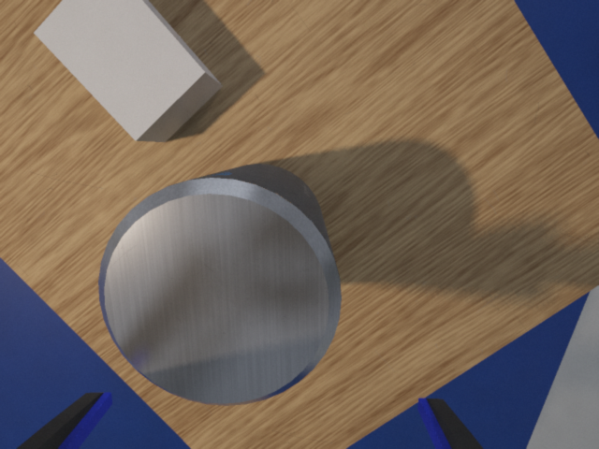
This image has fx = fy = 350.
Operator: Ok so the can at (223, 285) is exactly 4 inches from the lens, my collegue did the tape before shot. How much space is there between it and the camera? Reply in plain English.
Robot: The camera depth at the can at (223, 285) is 4 inches.
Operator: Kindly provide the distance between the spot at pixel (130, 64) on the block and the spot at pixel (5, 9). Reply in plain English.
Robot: The Euclidean distance from the spot at pixel (130, 64) on the block to the spot at pixel (5, 9) measures 3.7 inches.
